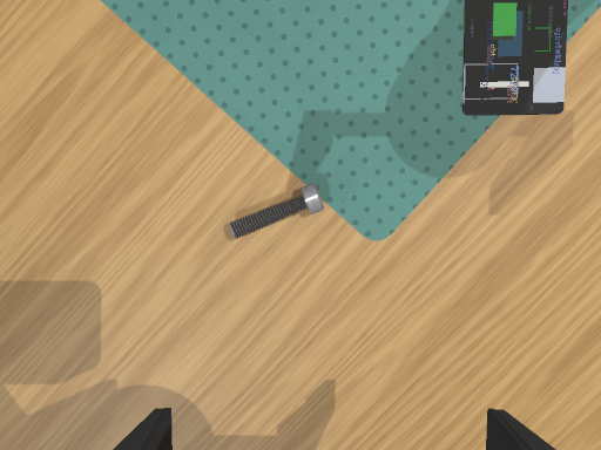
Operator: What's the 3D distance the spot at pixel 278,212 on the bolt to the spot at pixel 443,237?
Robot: I'd say 3.6 inches.
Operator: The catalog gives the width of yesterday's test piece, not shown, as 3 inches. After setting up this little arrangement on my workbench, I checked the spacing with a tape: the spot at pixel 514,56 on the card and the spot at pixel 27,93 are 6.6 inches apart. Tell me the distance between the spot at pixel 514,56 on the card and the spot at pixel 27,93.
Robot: It comes to 6.6 inches.
